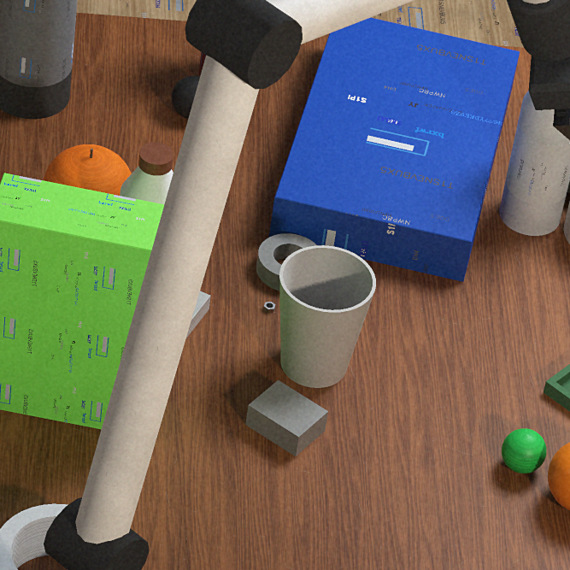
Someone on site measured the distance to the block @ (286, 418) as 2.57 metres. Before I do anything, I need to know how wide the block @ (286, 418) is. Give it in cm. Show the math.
Distance from the camera = 257.0 cm, as given
Endpoints: (256, 398), (317, 437)
Size in pixels = sqrt((317 - 256)^2 + (437 - 398)^2) = 72 px
Focal length: about 2940 px
Real size = distance from the camera * size in pixels / focal length = 257.0 * 72 / 2940 = 6.3 cm
